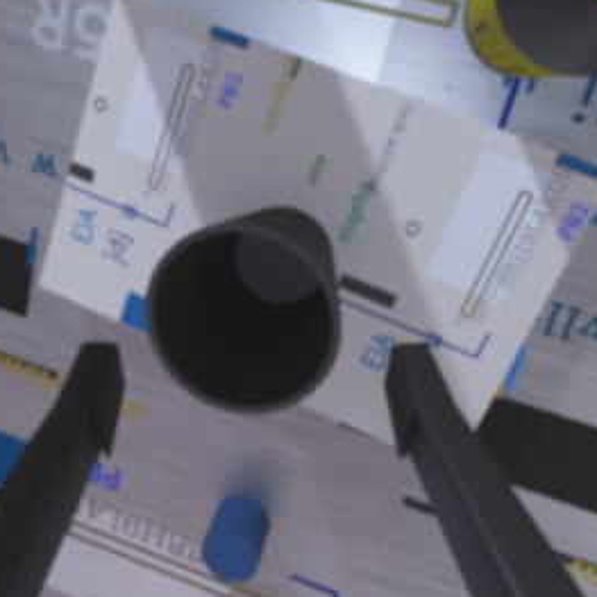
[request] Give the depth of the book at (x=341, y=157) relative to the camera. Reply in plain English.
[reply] It's 25.6 cm away.
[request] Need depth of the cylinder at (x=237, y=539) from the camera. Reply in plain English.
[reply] Roughly 33.2 cm from the viewpoint.
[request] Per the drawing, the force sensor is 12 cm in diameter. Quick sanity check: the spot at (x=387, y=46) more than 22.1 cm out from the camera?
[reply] yes
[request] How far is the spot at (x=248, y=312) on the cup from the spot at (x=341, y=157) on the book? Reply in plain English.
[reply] roughly 7.7 cm
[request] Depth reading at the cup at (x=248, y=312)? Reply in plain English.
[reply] Roughly 26.5 cm.
